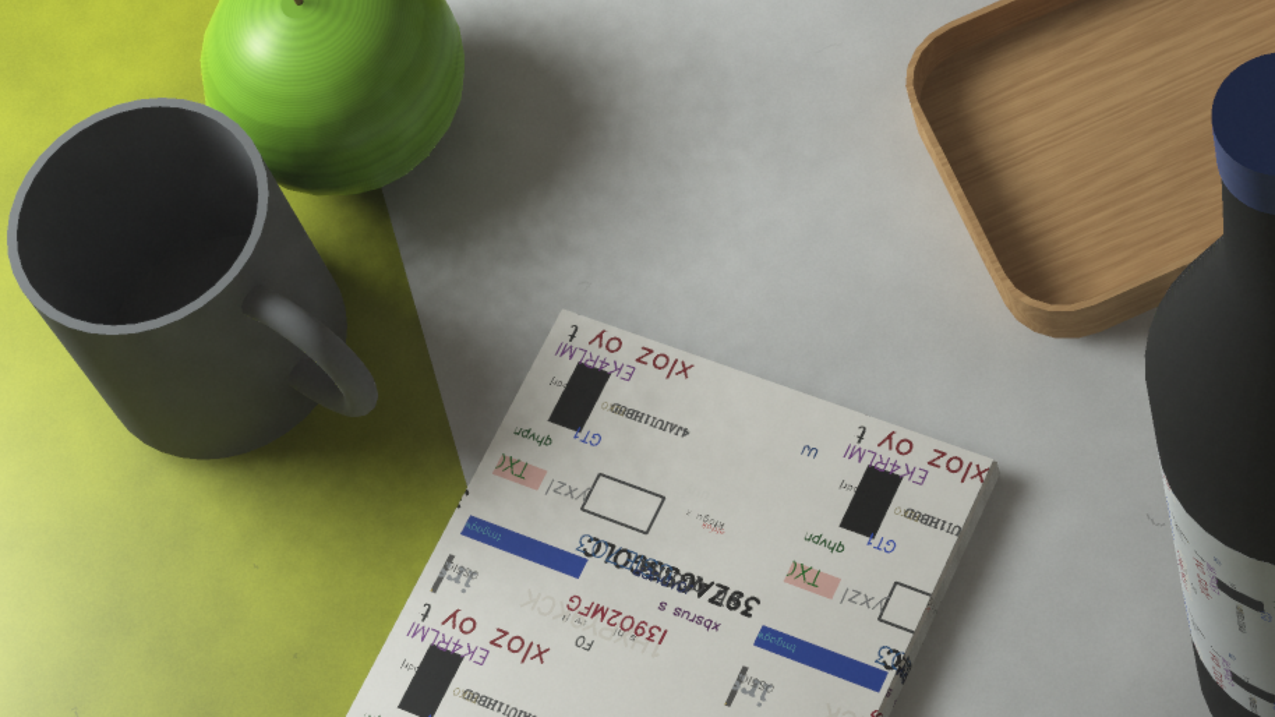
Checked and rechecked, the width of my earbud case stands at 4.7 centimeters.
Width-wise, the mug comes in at 7.6 centimeters.
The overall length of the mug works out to 11.4 centimeters.
